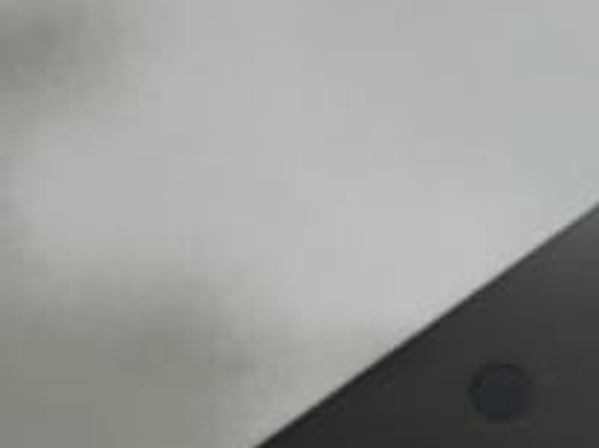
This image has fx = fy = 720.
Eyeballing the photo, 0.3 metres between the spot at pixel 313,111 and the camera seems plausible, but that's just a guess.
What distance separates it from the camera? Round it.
0.22 metres
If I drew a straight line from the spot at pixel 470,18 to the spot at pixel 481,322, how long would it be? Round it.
0.1 metres
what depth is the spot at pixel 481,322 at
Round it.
0.22 metres
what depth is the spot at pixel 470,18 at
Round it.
0.21 metres
